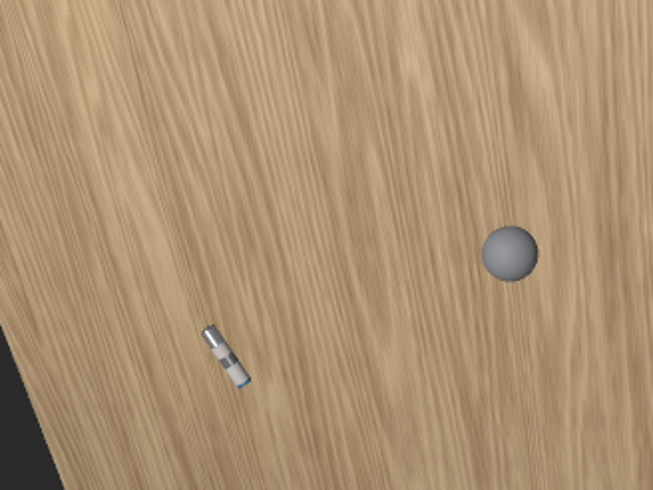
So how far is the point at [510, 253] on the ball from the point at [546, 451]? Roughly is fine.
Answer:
0.14 metres.
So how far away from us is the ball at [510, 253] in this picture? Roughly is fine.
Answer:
0.38 metres.
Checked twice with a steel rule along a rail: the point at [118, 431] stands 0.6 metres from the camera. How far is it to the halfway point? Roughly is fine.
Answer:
0.3 metres.
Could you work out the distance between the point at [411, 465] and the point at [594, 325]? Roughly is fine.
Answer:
0.16 metres.
